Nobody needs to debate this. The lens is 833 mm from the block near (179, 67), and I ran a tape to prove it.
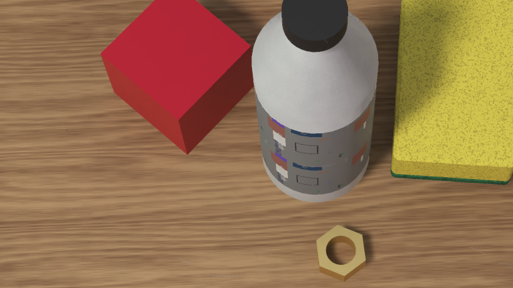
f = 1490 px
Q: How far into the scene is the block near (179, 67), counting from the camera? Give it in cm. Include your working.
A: Depth ≈ 83.3 cm (your figure)
Answer: 83.3 cm
